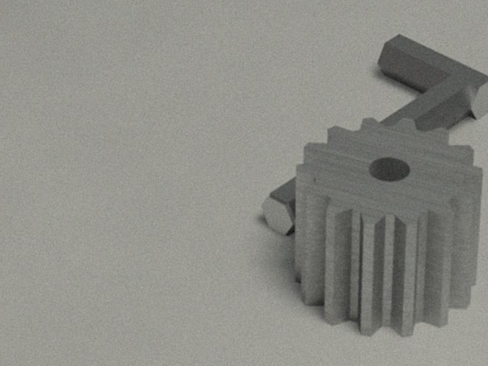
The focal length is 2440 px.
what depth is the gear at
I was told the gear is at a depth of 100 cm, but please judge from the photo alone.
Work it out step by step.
Actual span: about 3.0 cm
Edge pixels: (296, 226), (479, 228)
Span in pixels = sqrt((479 - 296)^2 + (228 - 226)^2) = 183 px
Distance = focal length * actual span / span in pixels = 2440 * 3.0 / 183 = 40.0 cm
